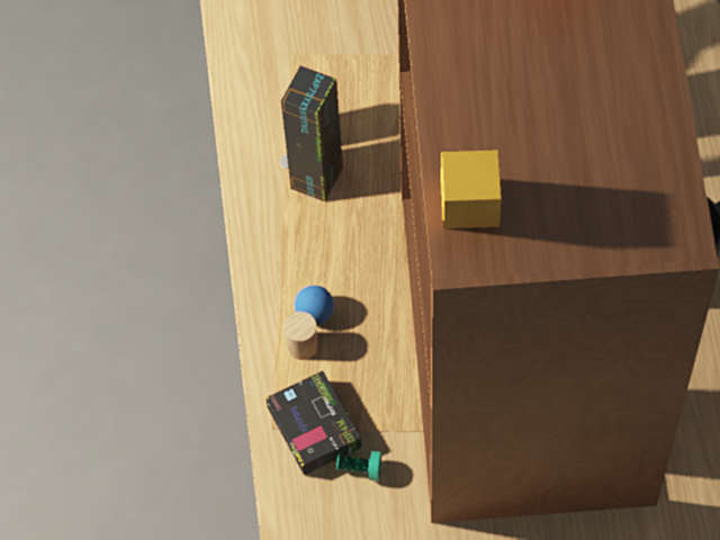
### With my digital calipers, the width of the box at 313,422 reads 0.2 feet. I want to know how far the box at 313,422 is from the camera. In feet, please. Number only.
6.3

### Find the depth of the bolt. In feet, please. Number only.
6.2

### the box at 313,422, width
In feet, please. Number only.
0.2

